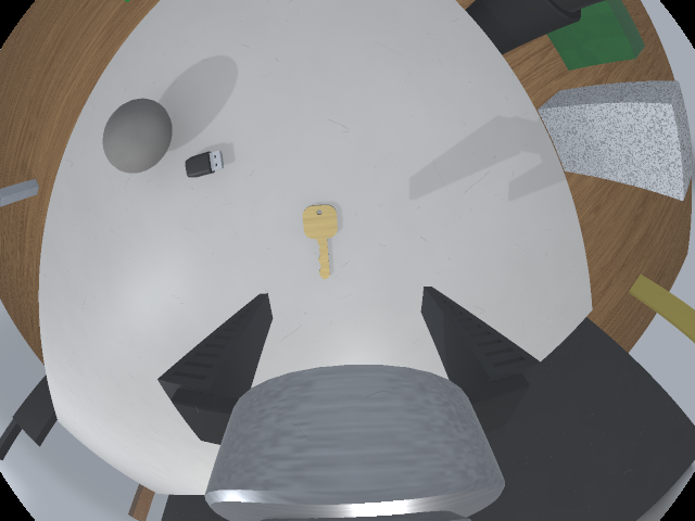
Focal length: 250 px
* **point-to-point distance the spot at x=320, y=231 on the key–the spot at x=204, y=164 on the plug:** 0.1 meters
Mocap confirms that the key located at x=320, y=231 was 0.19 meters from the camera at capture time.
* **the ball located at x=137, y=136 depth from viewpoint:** 0.11 meters
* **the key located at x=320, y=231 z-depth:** 0.19 meters
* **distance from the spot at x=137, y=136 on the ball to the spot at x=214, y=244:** 0.11 meters
